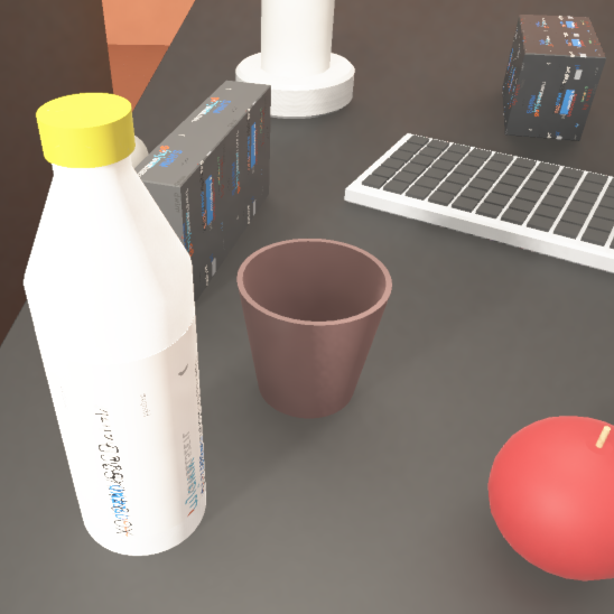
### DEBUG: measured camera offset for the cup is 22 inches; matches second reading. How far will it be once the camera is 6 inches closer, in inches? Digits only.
16

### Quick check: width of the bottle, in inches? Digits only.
3.2

